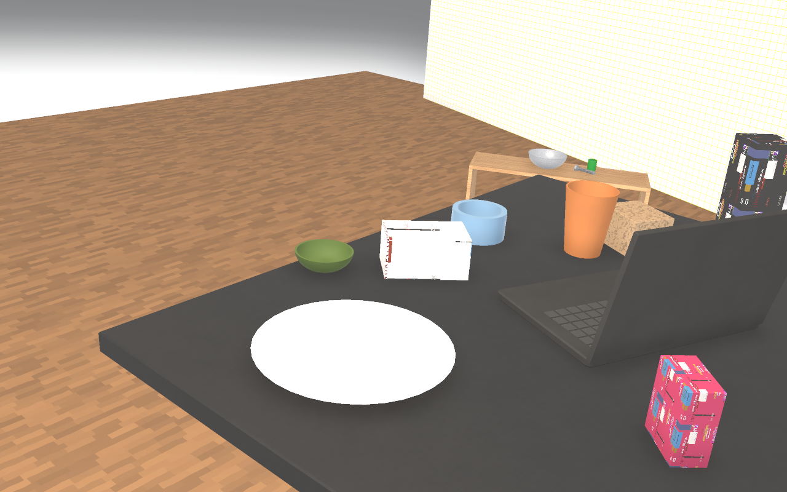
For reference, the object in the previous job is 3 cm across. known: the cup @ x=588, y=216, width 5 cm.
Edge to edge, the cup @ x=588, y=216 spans 5 cm.
